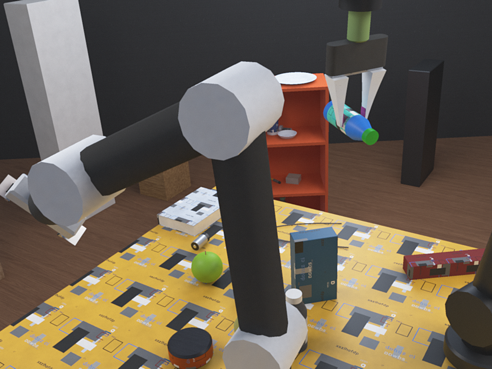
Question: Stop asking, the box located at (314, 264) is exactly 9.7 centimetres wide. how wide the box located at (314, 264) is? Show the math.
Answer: Physical span = 9.7 cm (from the question)
No estimate is needed, so the answer is 9.7 cm.
